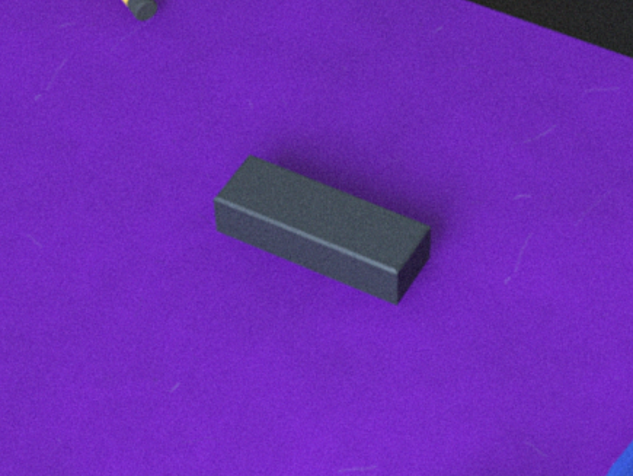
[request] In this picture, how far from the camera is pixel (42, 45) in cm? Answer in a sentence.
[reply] It's 119 cm away.
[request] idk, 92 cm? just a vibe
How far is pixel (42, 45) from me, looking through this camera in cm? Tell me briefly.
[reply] Around 119 cm.
